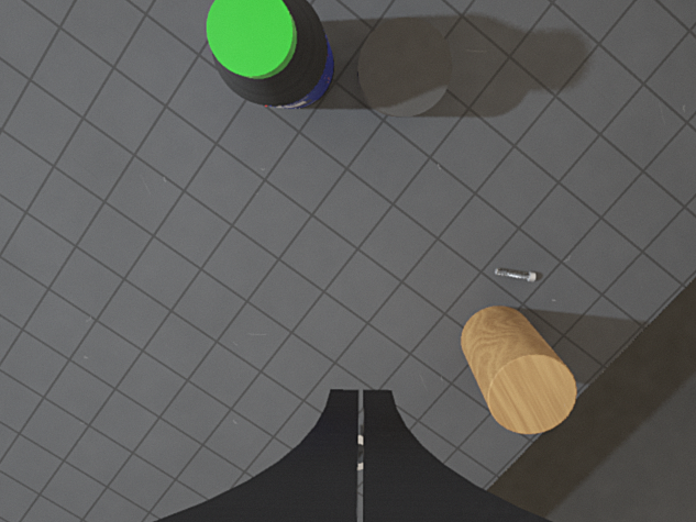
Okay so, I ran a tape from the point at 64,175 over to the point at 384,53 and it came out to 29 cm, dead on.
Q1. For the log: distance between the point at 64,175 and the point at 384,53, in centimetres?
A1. 29 cm.

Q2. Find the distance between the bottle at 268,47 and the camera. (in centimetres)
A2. 25.3 cm.

